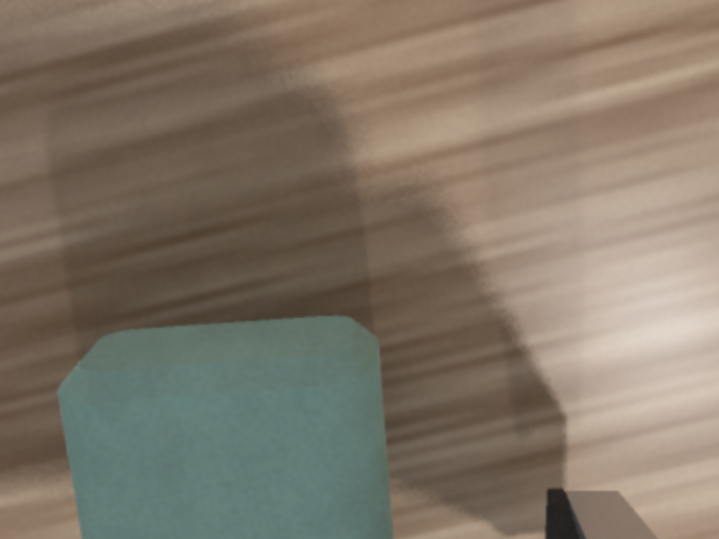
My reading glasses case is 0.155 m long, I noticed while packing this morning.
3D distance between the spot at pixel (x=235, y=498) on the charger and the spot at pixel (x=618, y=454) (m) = 0.055
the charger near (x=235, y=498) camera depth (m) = 0.113
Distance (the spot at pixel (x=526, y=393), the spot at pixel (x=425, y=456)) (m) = 0.017
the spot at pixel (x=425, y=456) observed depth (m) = 0.134
